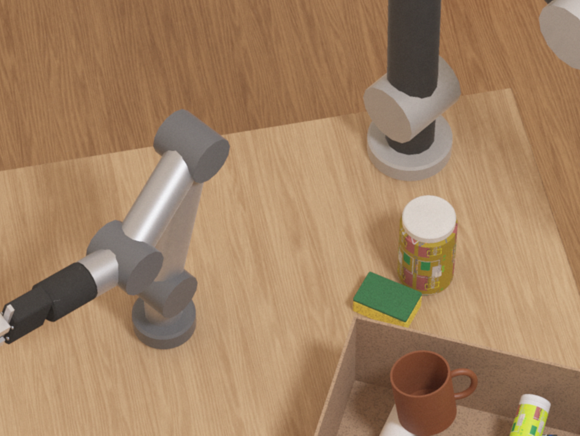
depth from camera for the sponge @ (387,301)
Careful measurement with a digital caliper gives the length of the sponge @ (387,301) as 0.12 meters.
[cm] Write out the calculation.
Real span ≈ 12.0 cm (your figure)
Edge pixels: (358, 289), (416, 313)
Span in pixels = √((416 - 358)² + (313 - 289)²) = 63 px
Focal length ≈ 2440 px
Distance = focal length · real span / span in pixels = 2440 · 12.0 / 63 = 464.8 cm
